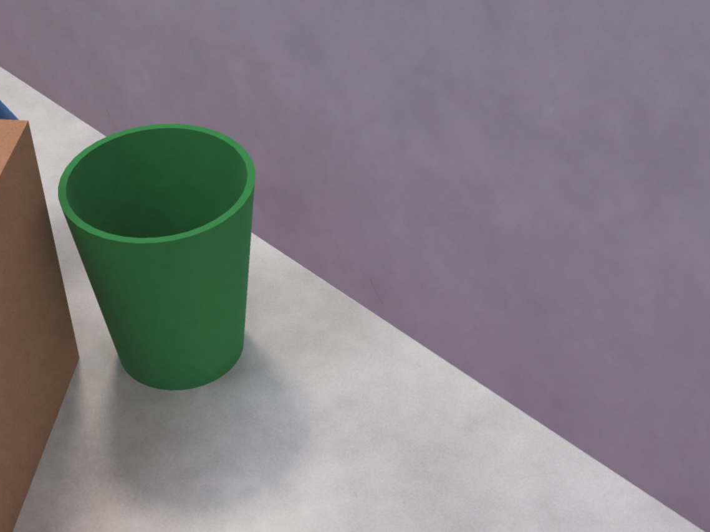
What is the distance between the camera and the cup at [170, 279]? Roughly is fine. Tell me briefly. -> It's about 20 in away.
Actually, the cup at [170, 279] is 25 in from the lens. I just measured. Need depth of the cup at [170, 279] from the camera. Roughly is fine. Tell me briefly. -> 25 in.
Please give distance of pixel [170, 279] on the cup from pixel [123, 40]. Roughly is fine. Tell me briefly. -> 30 in
